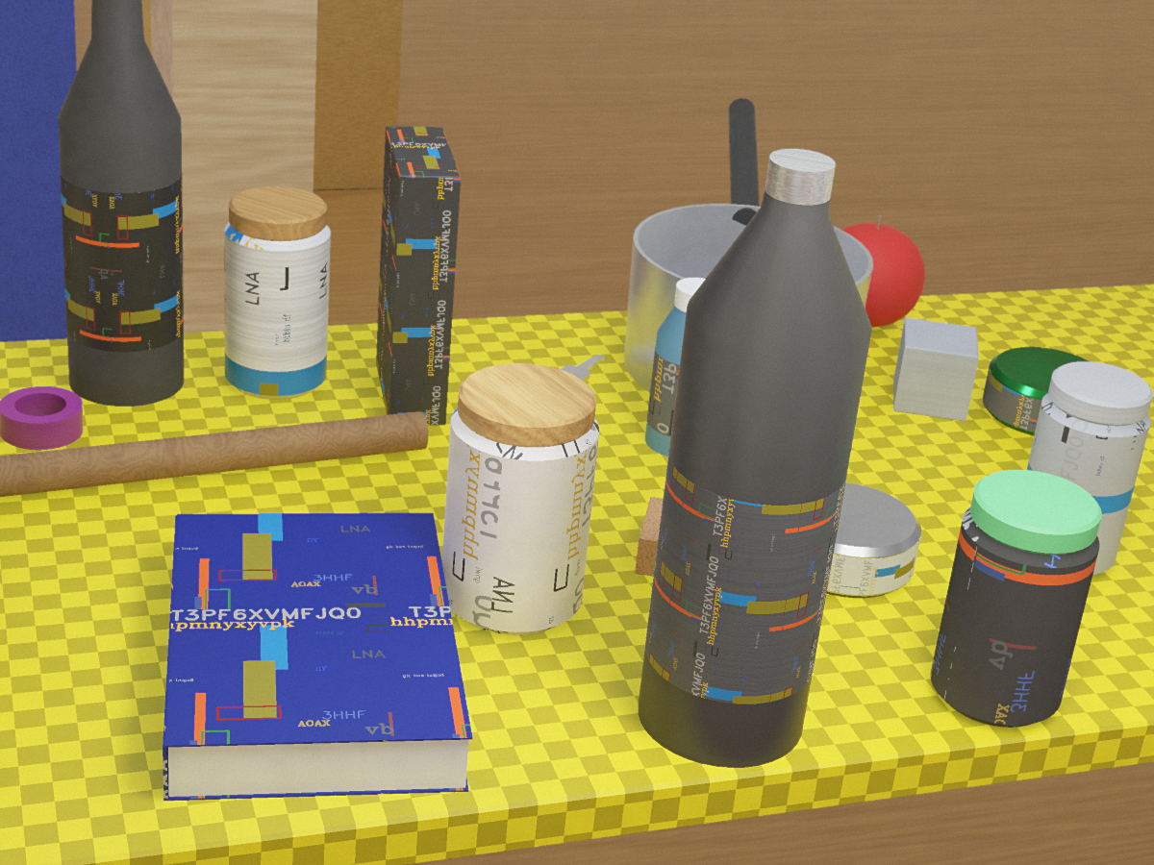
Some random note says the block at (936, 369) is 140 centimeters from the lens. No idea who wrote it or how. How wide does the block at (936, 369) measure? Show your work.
Depth ≈ 133.5 cm
Edges: (896, 363), (974, 375)
Apparent span = √((974 − 896)² + (375 − 363)²) = 79 px
Focal length ≈ 1910 px
Real span = depth × apparent span / focal length = 133.5 × 79 / 1910 = 5.5 cm
